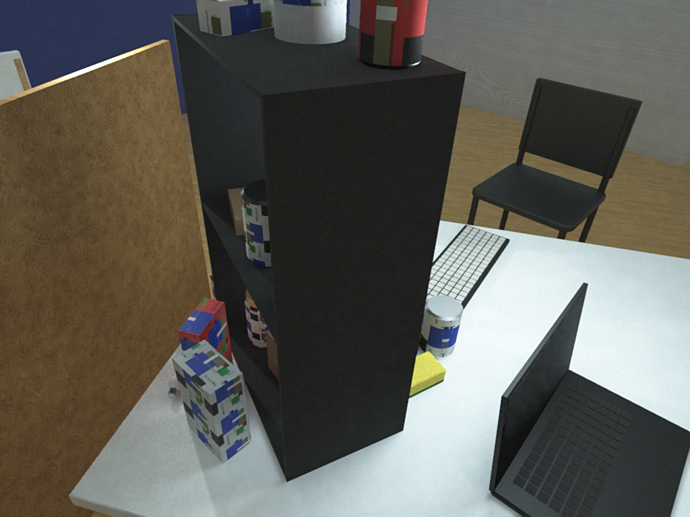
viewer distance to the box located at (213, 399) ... 69.2 cm
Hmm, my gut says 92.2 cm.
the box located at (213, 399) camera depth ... 69.2 cm
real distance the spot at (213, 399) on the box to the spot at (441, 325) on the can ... 44.6 cm
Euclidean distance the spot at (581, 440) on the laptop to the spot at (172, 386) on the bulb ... 71.8 cm
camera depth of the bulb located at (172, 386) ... 87.6 cm
